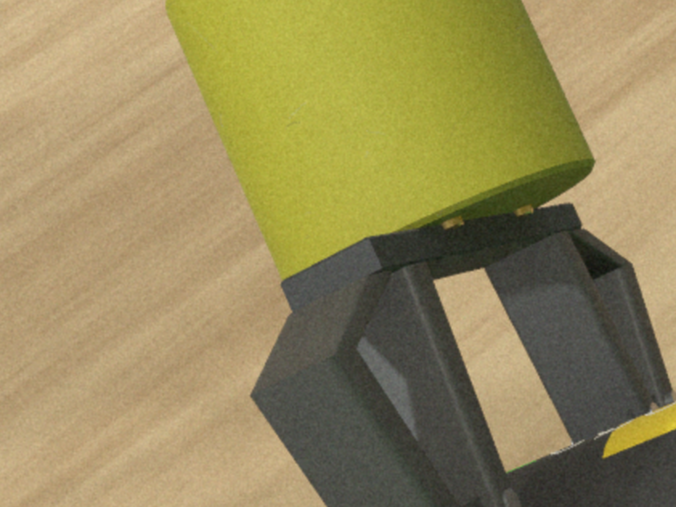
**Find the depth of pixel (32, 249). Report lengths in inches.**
18 inches

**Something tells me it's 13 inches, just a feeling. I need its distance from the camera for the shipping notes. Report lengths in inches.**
18 inches

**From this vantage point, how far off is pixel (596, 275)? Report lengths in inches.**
13.4 inches

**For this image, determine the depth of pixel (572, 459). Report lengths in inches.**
10.7 inches

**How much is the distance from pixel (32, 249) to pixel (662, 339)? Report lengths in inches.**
7.2 inches

